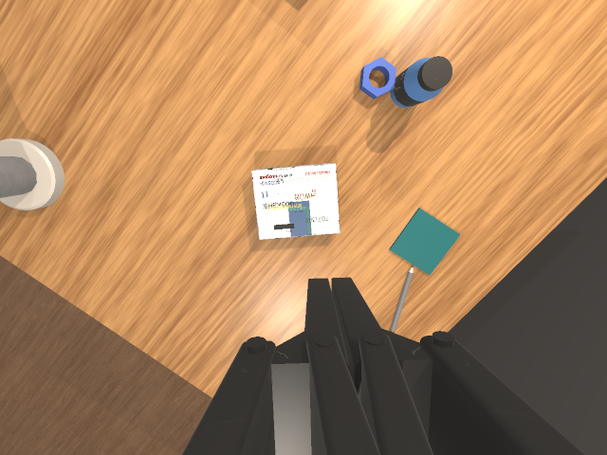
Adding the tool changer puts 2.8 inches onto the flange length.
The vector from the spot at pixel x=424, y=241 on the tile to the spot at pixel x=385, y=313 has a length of 4.7 inches.
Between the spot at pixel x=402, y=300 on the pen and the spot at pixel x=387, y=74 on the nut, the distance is 11.9 inches.
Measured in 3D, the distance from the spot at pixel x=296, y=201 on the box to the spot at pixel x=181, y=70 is 8.5 inches.
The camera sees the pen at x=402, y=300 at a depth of 18.6 inches.
